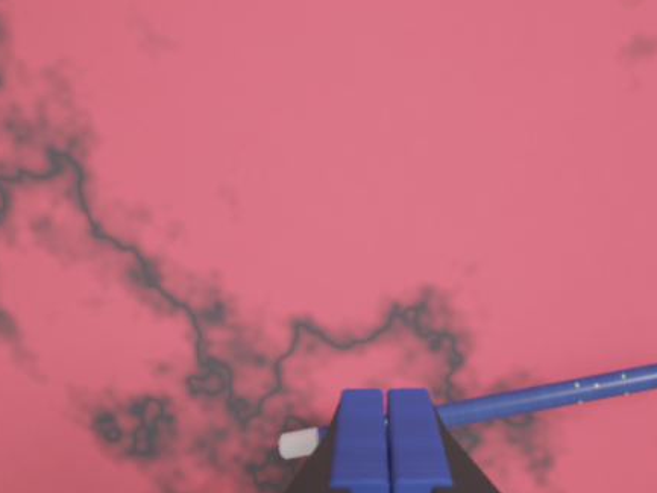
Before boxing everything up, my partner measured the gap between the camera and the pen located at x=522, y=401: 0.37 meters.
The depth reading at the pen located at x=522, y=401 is 0.37 meters.
